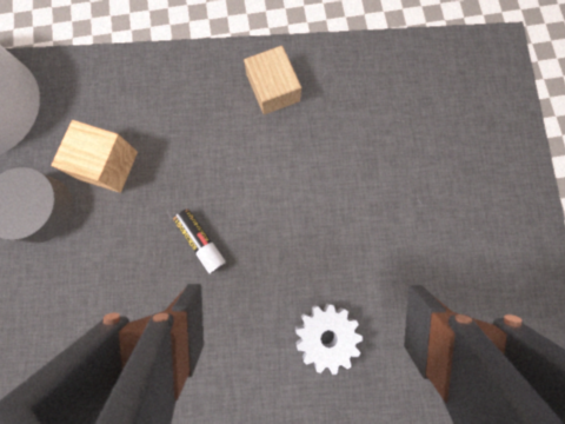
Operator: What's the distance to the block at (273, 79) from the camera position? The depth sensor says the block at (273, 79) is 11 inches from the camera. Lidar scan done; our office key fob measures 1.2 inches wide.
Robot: The depth of the block at (273, 79) is 11 inches.
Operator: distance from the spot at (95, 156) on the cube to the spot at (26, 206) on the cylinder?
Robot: A straight line from the spot at (95, 156) on the cube to the spot at (26, 206) on the cylinder would be 2.5 inches long.
